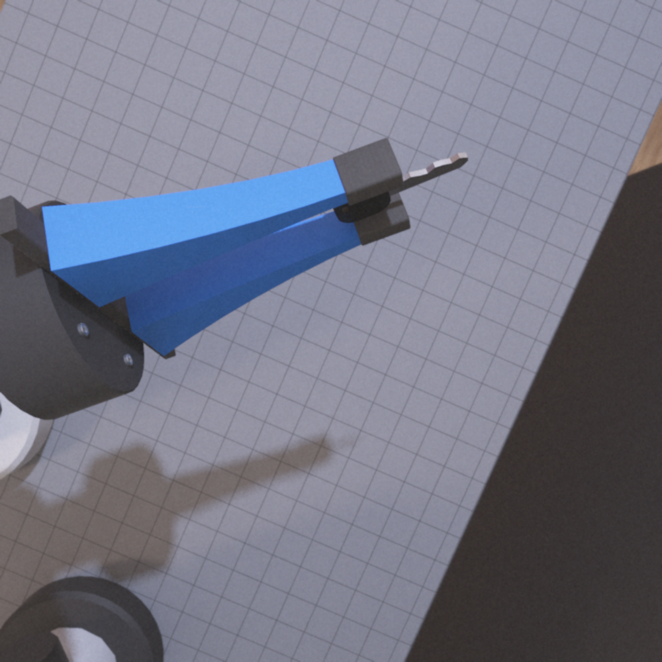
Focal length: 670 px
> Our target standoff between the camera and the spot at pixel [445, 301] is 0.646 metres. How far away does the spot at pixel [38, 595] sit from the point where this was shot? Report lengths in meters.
I'd say 0.521 metres.
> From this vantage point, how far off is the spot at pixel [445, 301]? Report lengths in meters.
Depth: 0.533 metres.
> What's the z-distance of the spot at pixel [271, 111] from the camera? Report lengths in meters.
Approximately 0.525 metres.
